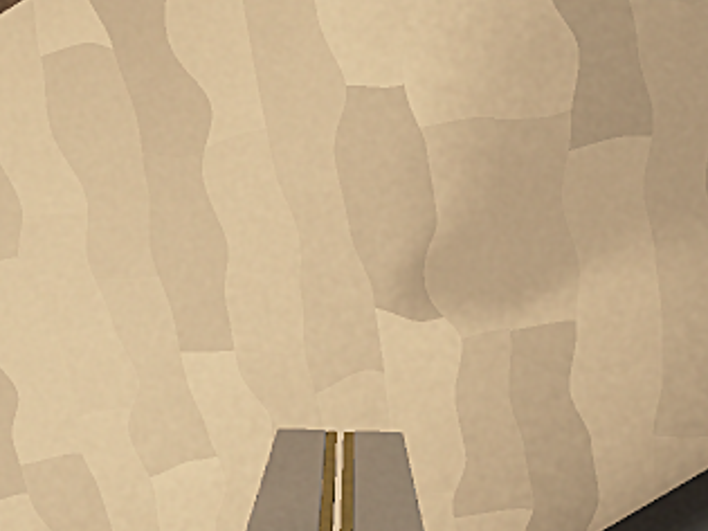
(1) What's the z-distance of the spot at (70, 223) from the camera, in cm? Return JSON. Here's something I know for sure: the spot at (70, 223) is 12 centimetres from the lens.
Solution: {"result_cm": 12}
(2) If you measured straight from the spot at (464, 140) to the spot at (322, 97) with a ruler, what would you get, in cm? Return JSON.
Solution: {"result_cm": 2.3}
